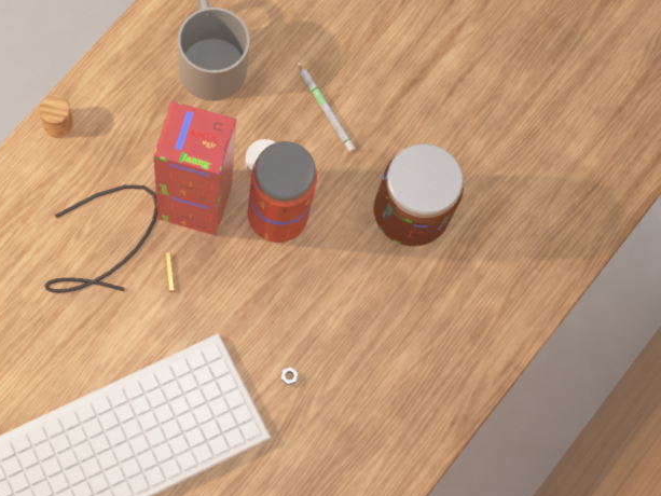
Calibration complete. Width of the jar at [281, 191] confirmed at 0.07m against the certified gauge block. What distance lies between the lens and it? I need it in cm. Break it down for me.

True size = 7.0 cm, as given
Opposite edges: (251, 188), (313, 195)
Size in pixels = sqrt((313 - 251)**2 + (195 - 188)**2) = 62 px
Focal length ~ 1470 px
Depth = focal length * true size / size in pixels = 1470 * 7.0 / 62 = 166.0 cm
